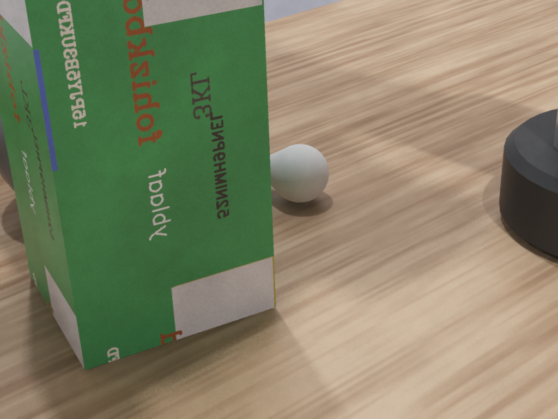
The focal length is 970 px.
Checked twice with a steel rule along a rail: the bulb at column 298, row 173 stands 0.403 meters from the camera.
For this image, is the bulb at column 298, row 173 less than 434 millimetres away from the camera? yes
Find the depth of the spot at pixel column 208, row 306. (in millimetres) approximately 334 millimetres
